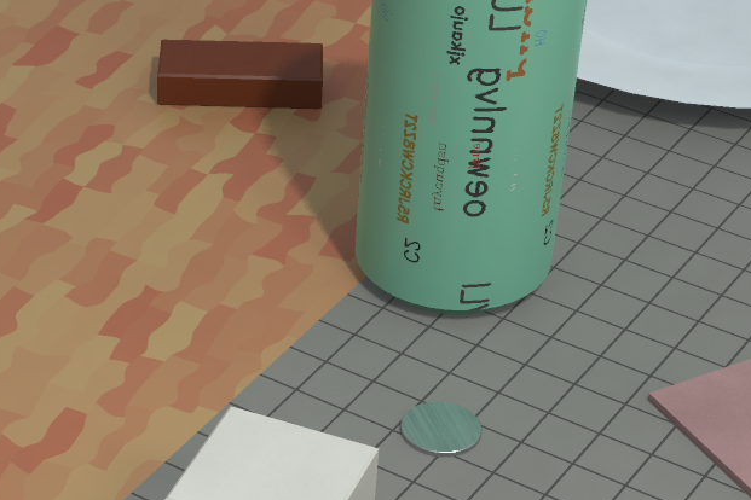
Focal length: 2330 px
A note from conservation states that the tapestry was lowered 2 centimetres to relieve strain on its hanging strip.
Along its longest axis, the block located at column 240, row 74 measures 6 centimetres.
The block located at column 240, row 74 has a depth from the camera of 85 centimetres.
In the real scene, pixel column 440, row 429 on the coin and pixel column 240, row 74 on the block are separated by 20 centimetres, point to point.
